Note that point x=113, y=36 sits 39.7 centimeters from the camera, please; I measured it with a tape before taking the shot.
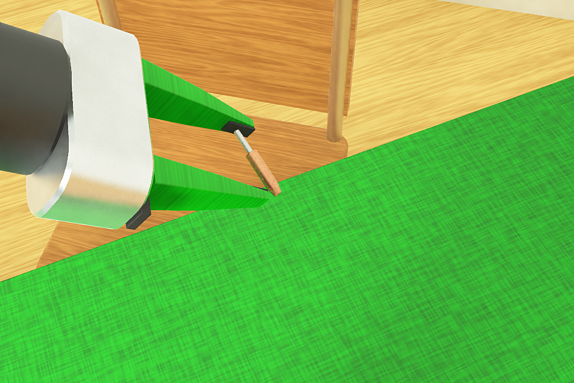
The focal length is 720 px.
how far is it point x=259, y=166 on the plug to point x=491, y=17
186.4 centimeters
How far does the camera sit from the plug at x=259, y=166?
46.1 centimeters
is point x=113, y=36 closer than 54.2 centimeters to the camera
Yes
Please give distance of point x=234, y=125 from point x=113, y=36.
10.1 centimeters
